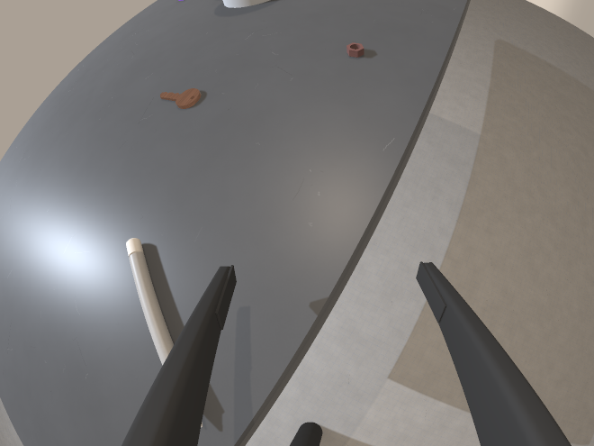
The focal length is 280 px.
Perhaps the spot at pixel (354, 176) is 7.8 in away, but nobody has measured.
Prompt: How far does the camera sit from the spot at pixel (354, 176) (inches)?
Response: Approx. 6 in

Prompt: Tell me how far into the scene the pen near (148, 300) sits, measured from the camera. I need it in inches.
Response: Approx. 5.2 in

